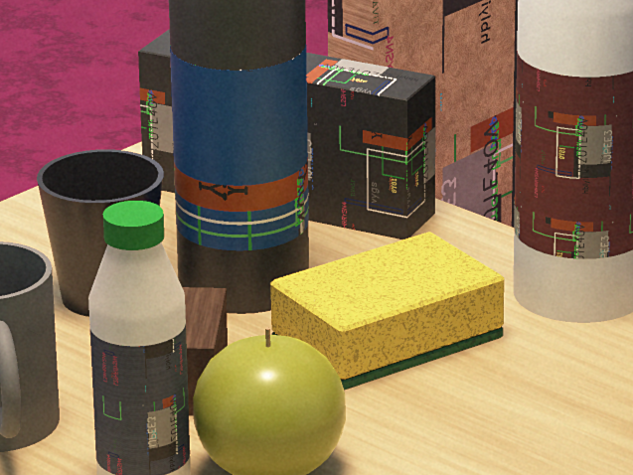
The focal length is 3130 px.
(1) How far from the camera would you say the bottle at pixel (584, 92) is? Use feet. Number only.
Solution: 5.6
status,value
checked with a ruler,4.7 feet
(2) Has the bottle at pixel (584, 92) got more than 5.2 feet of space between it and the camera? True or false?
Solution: false
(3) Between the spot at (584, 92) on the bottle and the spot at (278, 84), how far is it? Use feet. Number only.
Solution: 0.5
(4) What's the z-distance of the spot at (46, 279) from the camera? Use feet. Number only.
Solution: 4.5
